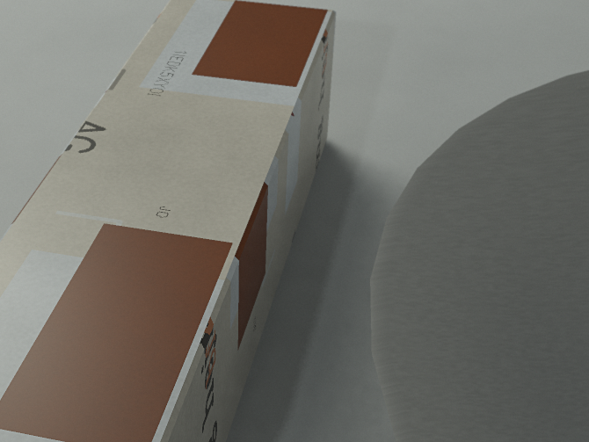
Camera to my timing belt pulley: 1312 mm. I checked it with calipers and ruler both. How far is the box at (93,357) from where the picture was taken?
The depth of the box at (93,357) is 153 mm.
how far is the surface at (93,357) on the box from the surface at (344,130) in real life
Between the surface at (93,357) on the box and the surface at (344,130), the distance is 144 mm.
